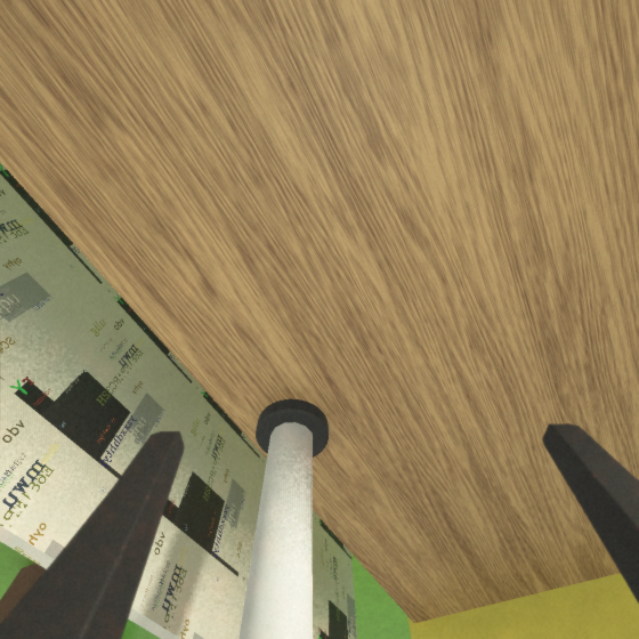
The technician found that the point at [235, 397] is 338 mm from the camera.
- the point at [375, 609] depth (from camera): 1598 mm
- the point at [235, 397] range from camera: 338 mm
